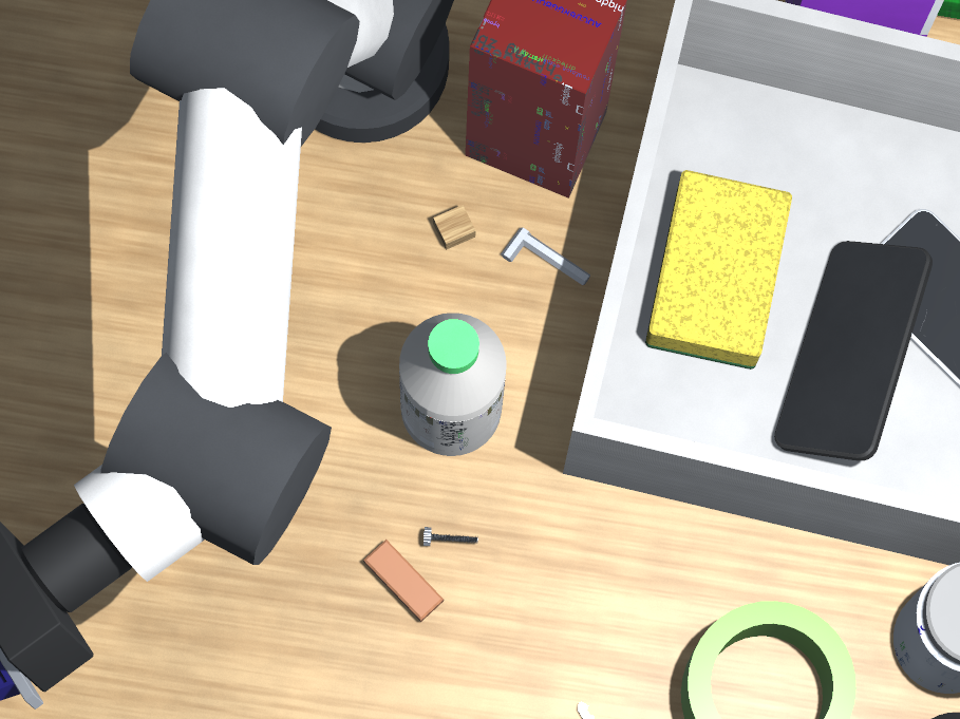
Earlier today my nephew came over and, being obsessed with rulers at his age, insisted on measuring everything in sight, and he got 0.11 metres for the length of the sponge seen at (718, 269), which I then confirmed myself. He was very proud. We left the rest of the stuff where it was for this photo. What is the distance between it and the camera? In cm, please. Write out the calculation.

True span ~ 11.0 cm (from the question)
Opposite edges: (701, 358), (738, 181)
Apparent span = sqrt((738 - 701)**2 + (358 - 181)**2) = 181 px
Focal length ~ 2790 px
Depth = focal length * true span / apparent span = 2790 * 11.0 / 181 = 169.6 cm
